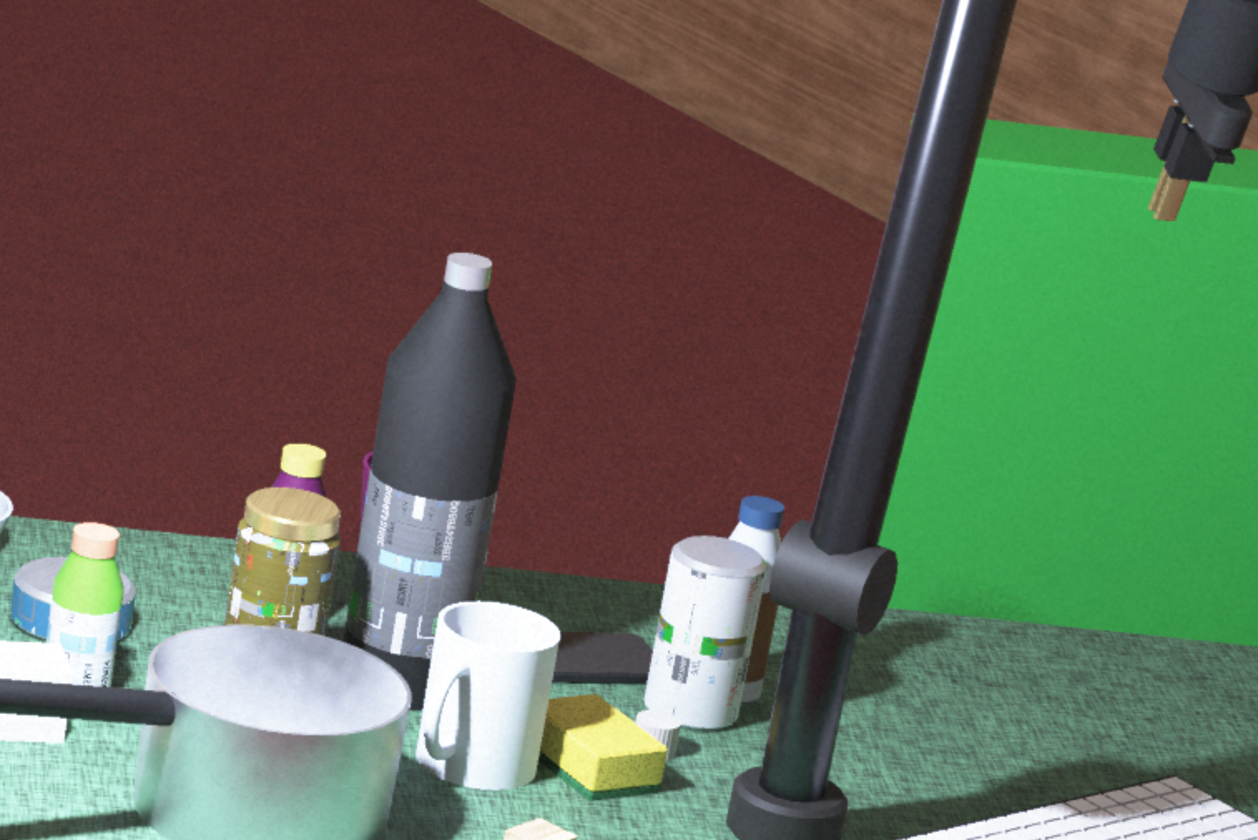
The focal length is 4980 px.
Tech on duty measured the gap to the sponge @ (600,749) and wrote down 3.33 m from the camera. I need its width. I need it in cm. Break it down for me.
Depth = 333.0 cm (as stated)
Opposite edges: (547, 712), (653, 793)
Apparent size = √((653 − 547)² + (793 − 712)²) = 133 px
True size = depth × apparent size ÷ focal length = 333.0 × 133 ÷ 4980 = 8.9 cm
